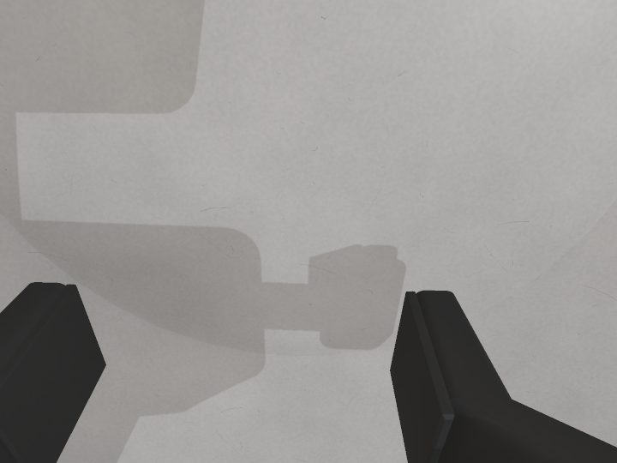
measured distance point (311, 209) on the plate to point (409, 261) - 27 millimeters
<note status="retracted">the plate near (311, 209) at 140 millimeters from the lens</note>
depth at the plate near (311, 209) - 89 millimeters
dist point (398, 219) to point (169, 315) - 65 millimeters
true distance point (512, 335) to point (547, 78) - 63 millimeters
